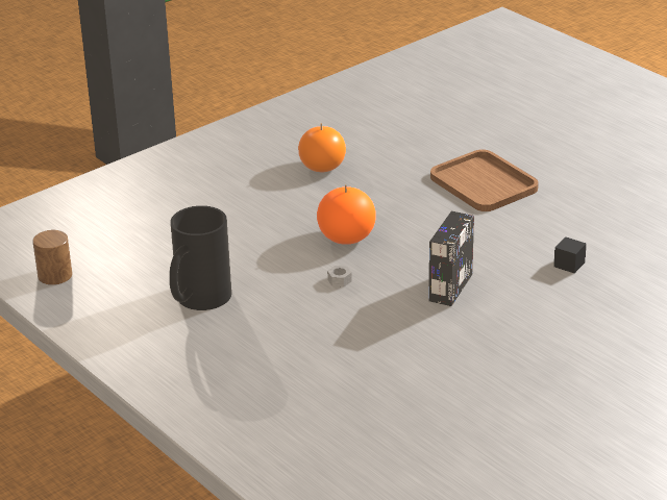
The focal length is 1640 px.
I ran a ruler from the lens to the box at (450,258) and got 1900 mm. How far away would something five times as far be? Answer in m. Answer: 9.5 m
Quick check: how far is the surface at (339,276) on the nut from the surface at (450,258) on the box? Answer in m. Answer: Around 0.15 m
